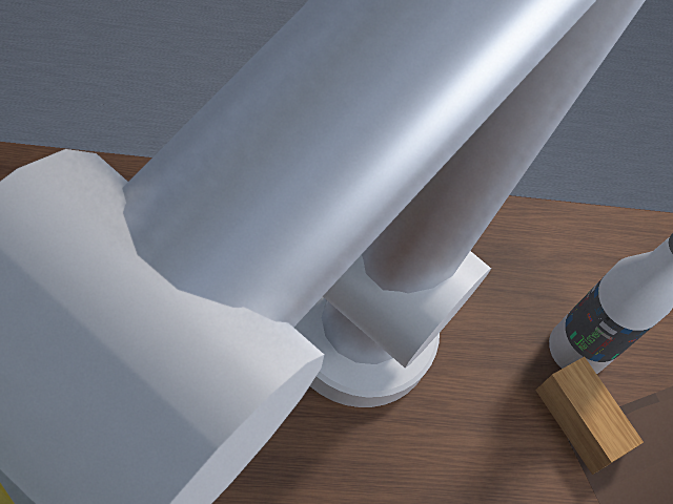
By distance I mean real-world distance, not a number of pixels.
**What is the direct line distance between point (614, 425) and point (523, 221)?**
That's roughly 23.6 cm.

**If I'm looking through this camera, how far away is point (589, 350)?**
Close to 96.5 cm.

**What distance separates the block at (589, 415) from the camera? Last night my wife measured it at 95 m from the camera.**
I think there's been a mix-up: it looks like 95 cm, not 95 m.

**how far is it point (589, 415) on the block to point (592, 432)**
Roughly 1.5 cm.

